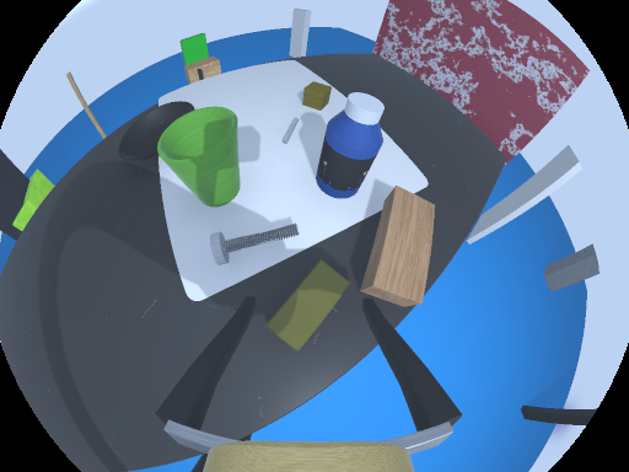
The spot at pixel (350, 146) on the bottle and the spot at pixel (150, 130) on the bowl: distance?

31.7 cm

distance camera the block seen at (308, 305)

15.5 cm

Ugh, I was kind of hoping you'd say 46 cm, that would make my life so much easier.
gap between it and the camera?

15.5 cm

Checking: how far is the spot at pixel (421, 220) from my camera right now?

18.7 cm

